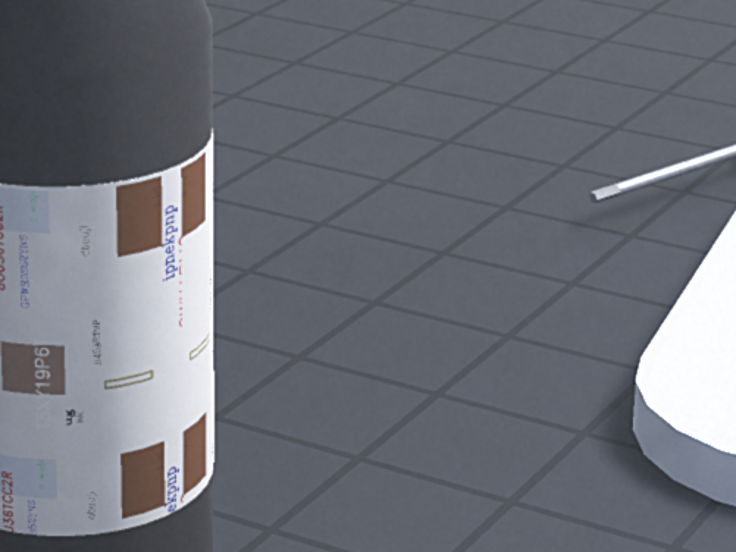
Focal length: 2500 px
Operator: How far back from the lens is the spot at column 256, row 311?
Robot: Somewhere near 0.696 m.
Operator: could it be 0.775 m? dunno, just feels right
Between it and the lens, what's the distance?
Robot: Estimated at 0.696 m.
